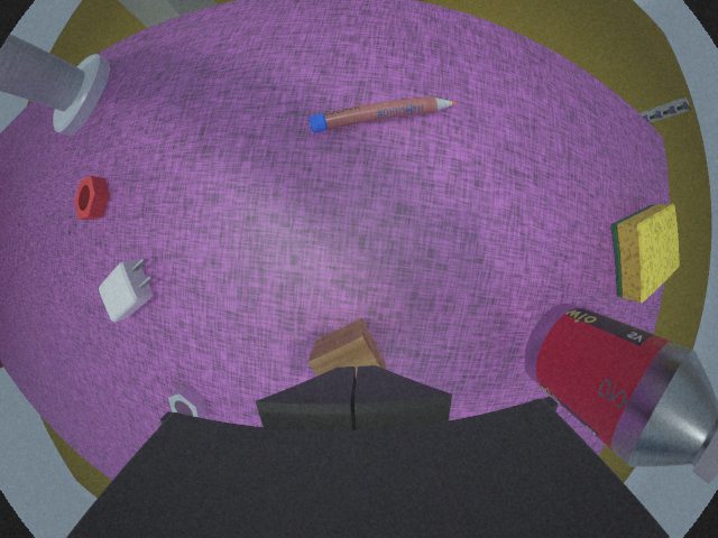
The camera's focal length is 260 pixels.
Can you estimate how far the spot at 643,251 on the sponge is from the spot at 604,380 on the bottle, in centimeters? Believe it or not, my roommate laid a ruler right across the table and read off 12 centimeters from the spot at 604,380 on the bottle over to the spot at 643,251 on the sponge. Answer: 12 centimeters
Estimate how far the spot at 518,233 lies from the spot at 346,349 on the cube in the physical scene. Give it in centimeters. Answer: roughly 12.3 centimeters
